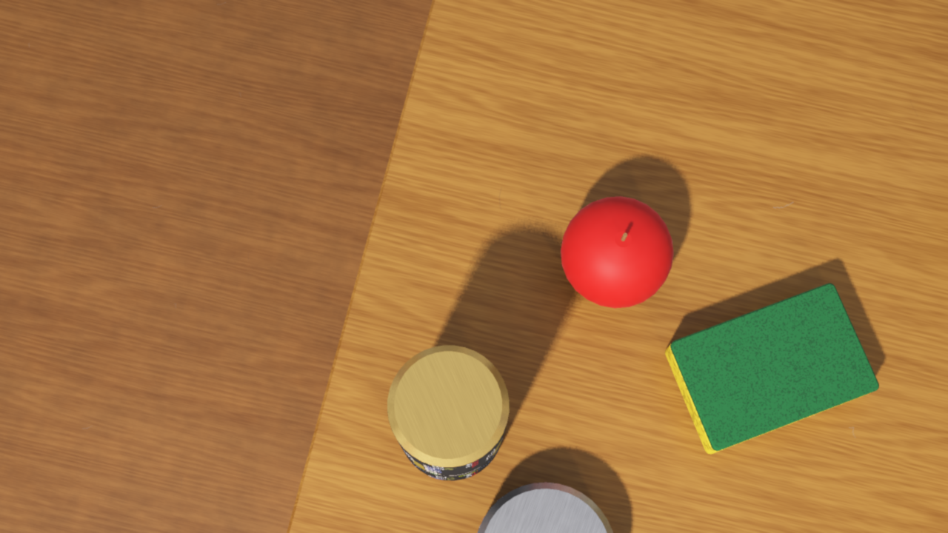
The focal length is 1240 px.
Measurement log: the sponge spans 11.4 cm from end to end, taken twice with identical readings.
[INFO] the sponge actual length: 11.4 cm
